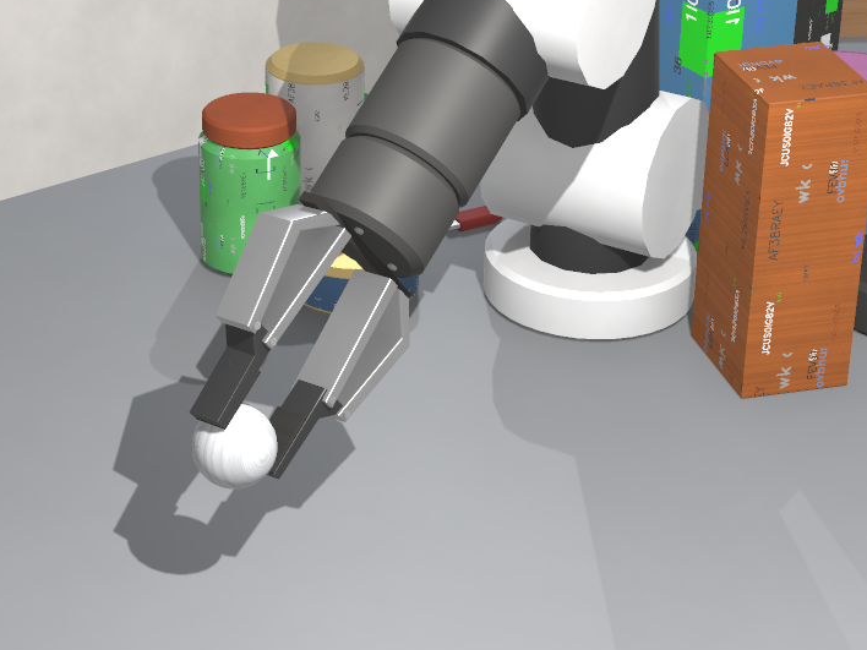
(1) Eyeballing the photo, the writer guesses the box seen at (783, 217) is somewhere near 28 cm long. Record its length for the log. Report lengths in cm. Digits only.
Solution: 21
